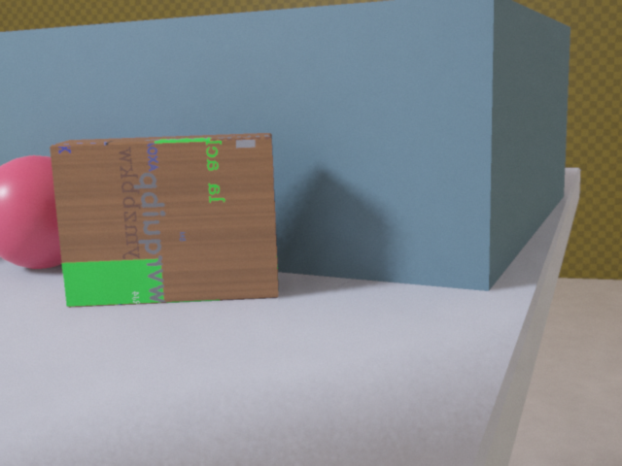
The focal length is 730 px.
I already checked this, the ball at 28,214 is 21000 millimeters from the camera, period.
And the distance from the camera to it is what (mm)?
21000 millimeters can't be right. It looks like about 340 millimeters.
